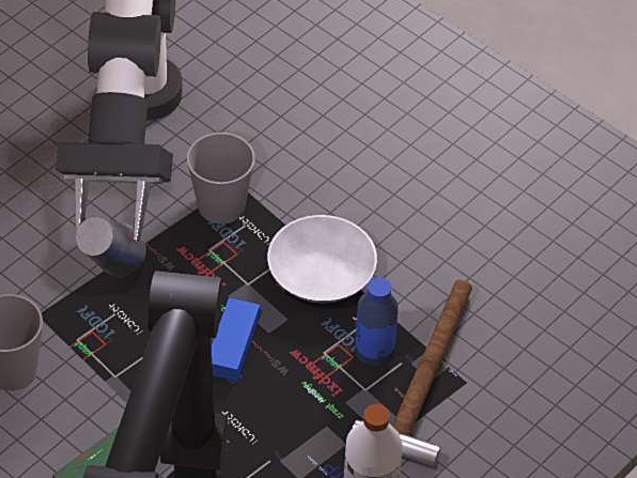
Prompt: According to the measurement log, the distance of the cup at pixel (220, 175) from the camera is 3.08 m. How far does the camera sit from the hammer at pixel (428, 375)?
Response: roughly 2.88 m

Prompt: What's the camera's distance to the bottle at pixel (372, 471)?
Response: roughly 2.66 m

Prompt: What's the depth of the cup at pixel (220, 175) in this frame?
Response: 3.08 m

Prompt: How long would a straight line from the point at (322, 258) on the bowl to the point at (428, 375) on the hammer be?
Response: roughly 0.24 m

